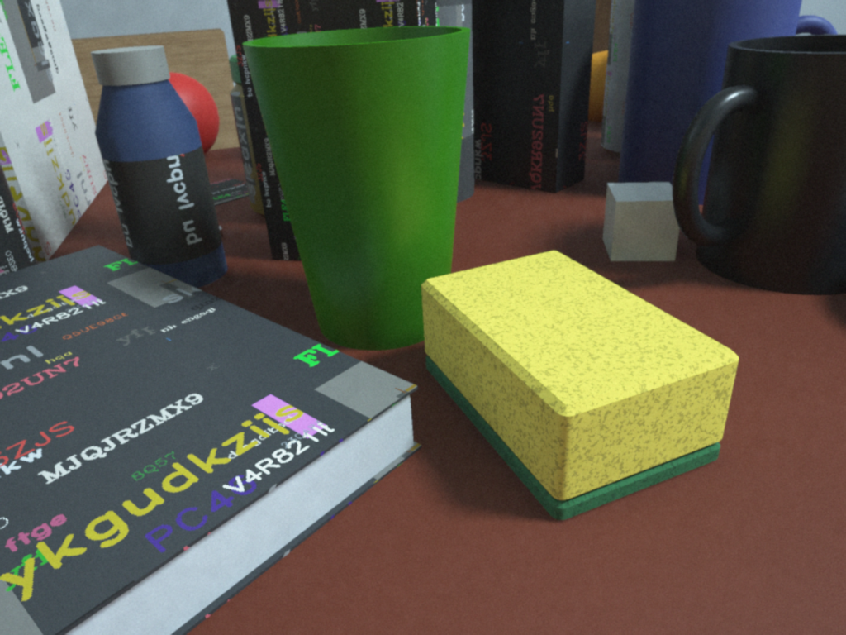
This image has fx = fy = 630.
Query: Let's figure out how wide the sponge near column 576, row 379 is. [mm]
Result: 64
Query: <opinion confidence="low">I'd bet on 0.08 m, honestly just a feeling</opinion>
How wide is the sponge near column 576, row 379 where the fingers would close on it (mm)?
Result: 64
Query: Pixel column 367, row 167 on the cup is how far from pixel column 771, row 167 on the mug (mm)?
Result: 168
